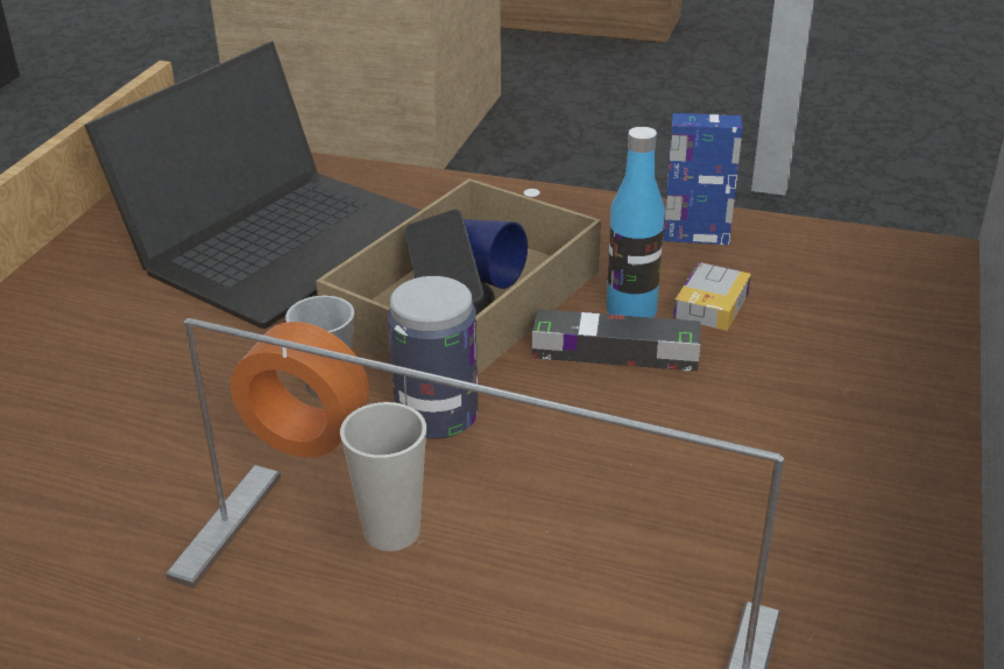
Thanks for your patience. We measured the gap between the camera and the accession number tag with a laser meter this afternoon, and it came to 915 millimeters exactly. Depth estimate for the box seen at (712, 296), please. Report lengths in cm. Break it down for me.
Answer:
Physical span ≈ 7.1 cm
Edges: (682, 288), (742, 303)
Apparent span = √((742 - 682)² + (303 - 288)²) = 62 px
Focal length ≈ 1190 px
Depth = focal length × physical span / apparent span = 1190 × 7.1 / 62 = 136.3 cm
